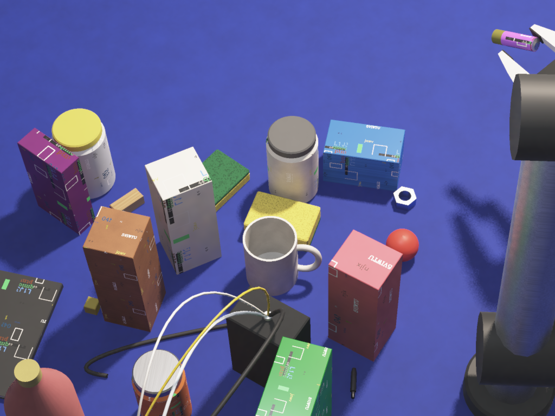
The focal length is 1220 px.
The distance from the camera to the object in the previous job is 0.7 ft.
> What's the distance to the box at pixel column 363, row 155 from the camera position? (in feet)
6.2 ft.
